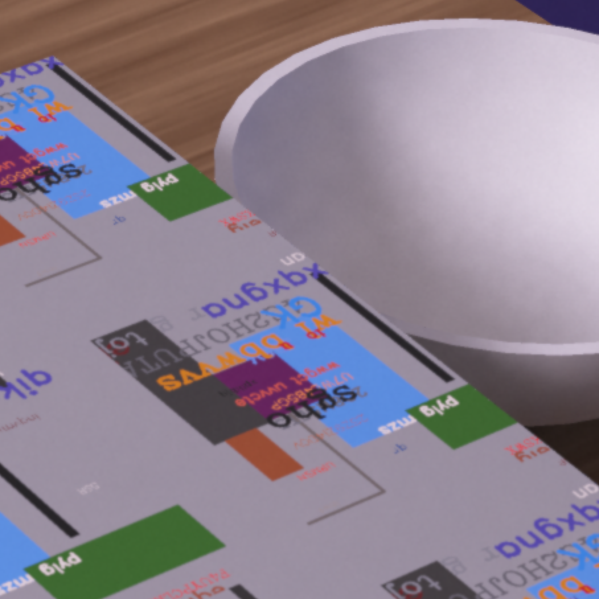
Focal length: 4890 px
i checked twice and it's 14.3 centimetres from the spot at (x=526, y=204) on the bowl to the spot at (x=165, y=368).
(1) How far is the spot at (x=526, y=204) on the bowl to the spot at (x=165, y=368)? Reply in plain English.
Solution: It's 14.3 centimetres.
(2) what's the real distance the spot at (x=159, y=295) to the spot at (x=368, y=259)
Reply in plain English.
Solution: Straight line: 10.4 centimetres.
